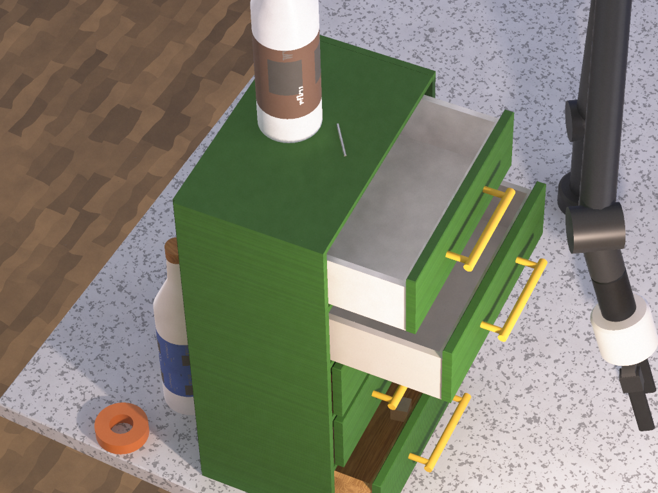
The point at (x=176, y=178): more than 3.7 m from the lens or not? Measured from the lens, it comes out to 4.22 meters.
Yes
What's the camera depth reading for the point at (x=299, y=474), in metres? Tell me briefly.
That's 3.67 m.
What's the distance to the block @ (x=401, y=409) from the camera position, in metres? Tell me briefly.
That's 3.83 m.
